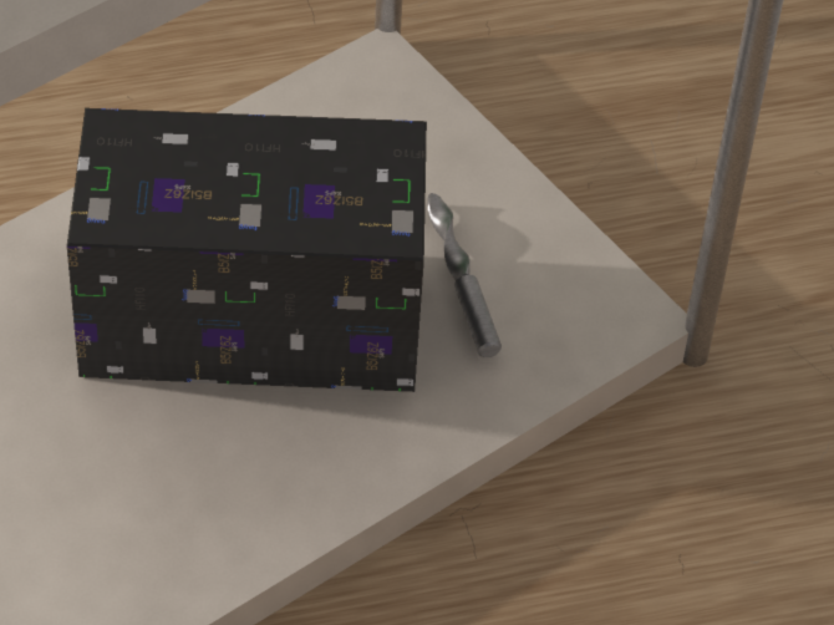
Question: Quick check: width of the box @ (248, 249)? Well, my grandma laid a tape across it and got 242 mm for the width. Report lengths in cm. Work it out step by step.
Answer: Real size ≈ 24.2 cm (given)
So the width is 24.2 cm.
